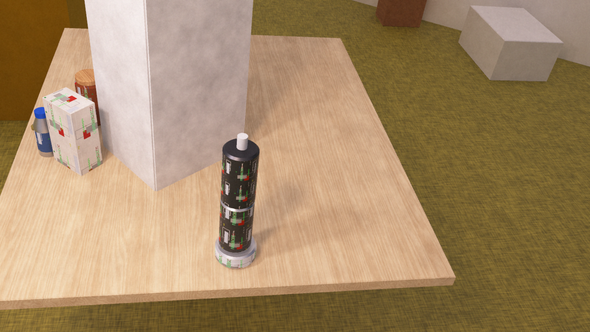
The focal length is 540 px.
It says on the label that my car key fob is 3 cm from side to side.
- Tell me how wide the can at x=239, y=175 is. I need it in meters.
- ~0.063 m
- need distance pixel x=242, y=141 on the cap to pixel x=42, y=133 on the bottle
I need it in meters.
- ~0.589 m
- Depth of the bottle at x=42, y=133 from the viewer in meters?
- ~1.266 m
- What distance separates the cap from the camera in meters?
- ~0.947 m
